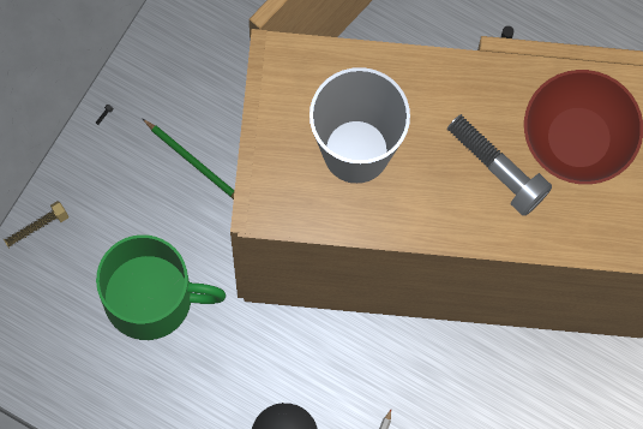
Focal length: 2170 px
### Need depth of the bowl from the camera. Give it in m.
2

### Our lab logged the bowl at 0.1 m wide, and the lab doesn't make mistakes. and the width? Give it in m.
0.1

